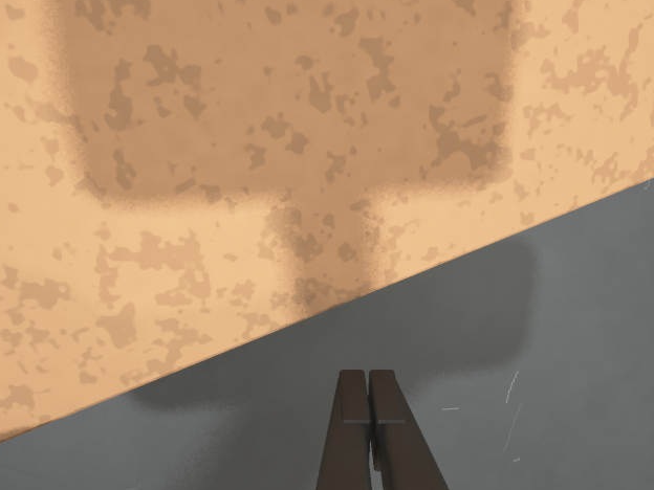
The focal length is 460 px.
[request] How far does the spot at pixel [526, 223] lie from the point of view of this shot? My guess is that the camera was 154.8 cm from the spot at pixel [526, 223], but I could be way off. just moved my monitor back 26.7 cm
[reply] The camera sees the spot at pixel [526, 223] at a depth of 7.9 cm.
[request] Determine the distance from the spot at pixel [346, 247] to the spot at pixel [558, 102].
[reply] The segment joining the spot at pixel [346, 247] and the spot at pixel [558, 102] has a length of 4.1 cm.
